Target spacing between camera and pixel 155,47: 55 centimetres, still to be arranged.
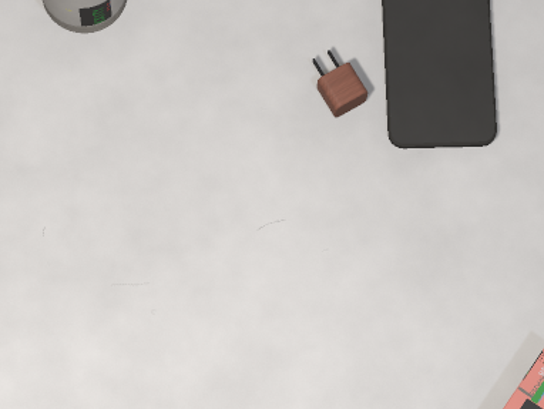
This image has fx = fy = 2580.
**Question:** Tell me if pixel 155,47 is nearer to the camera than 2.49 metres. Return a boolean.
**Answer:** True

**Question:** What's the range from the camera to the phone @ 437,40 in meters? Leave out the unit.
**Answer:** 1.86

